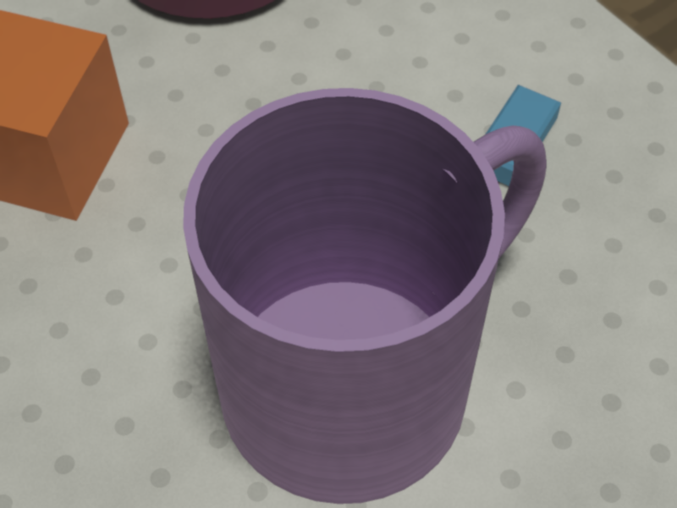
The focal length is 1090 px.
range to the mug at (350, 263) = 37 cm.
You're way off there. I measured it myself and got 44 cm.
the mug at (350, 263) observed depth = 44 cm.
